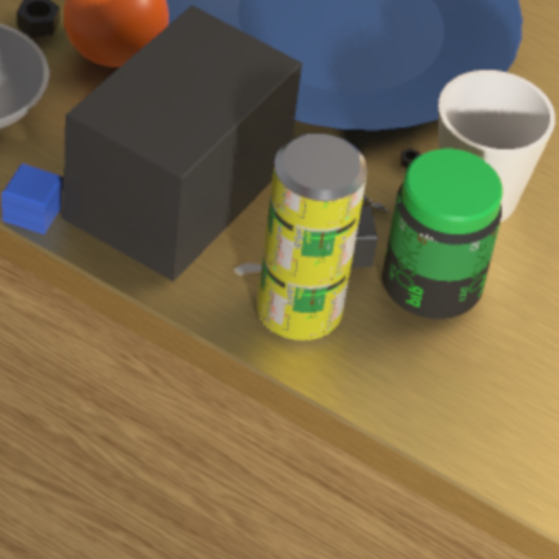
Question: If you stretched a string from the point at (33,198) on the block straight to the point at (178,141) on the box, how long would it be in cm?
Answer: 10.7cm

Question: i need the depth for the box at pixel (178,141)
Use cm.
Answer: 120.6cm

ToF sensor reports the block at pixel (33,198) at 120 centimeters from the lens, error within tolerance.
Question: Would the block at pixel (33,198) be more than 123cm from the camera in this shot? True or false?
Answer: false

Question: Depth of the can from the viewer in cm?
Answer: 112.5cm

